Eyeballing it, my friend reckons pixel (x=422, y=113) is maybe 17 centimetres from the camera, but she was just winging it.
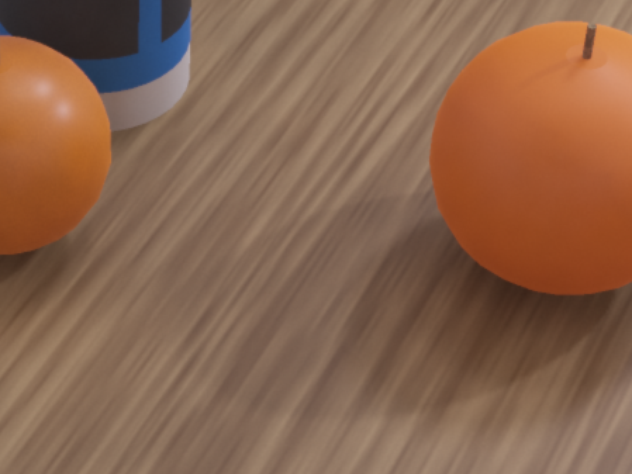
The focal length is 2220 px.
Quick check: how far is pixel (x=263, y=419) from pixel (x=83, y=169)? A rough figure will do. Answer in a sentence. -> The distance is about 8 centimetres.
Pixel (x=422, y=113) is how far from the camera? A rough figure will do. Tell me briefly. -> Looks like 68 centimetres.
